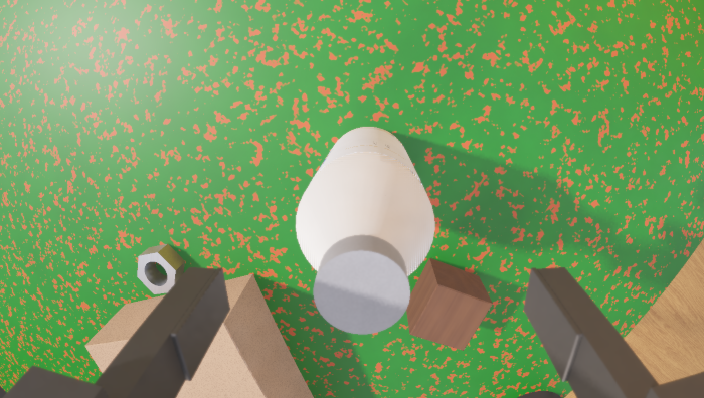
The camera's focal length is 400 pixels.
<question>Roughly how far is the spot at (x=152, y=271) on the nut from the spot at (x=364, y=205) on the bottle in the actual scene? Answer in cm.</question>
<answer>My estimate is 27.4 cm.</answer>
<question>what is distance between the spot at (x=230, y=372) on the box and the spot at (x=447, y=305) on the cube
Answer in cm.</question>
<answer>About 17.1 cm.</answer>
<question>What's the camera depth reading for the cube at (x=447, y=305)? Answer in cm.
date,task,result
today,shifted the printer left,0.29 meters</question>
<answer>28.4 cm, roughly.</answer>
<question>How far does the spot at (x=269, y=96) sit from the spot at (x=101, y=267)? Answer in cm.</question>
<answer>I'd say 24.7 cm.</answer>
